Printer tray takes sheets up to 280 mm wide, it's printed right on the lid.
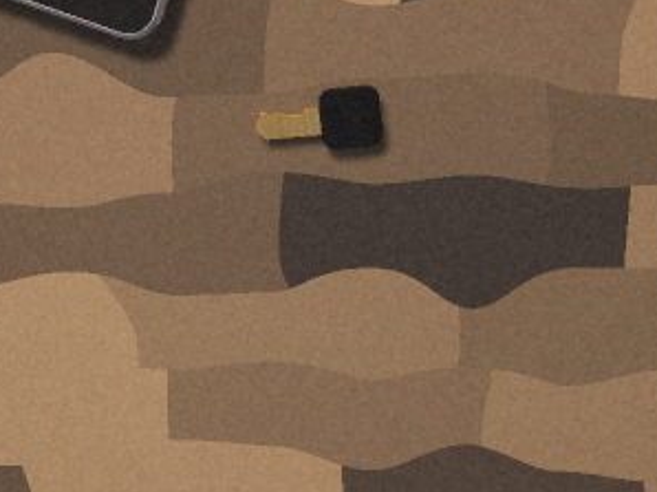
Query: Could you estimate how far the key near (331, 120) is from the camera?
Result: 344 mm
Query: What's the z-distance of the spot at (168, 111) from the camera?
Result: 349 mm
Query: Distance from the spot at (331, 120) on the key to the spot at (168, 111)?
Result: 53 mm
